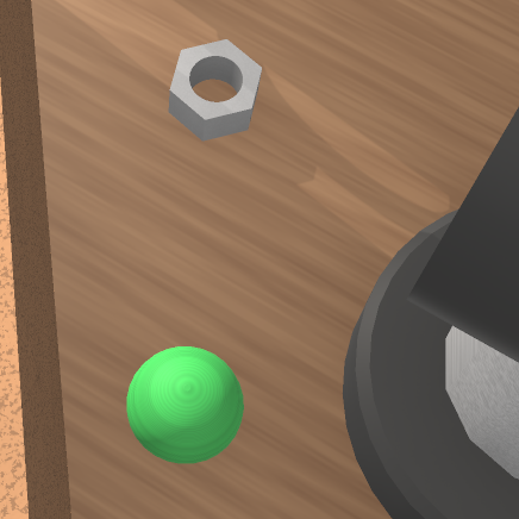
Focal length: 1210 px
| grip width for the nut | 0.032 m. |
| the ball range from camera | 0.392 m. |
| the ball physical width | 0.038 m. |
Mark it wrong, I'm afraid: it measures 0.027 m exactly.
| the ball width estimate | 0.027 m. |
